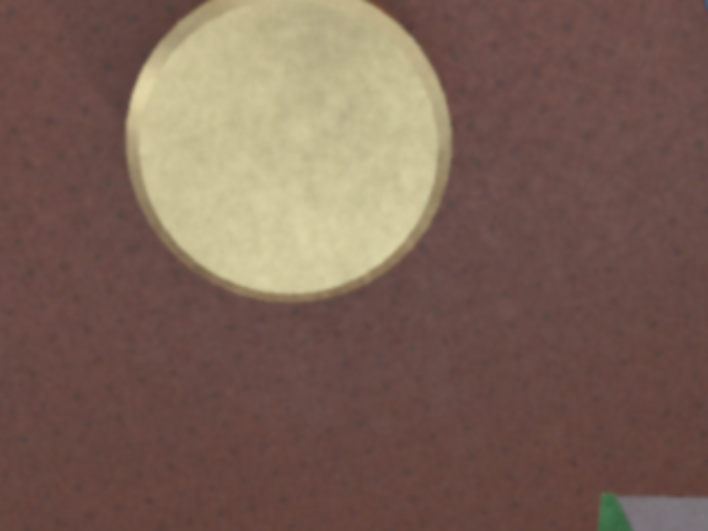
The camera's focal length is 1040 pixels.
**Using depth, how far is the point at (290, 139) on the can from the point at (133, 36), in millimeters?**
61mm

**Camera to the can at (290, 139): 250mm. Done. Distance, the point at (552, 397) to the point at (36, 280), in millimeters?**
155mm

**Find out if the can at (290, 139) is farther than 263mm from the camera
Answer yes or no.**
No

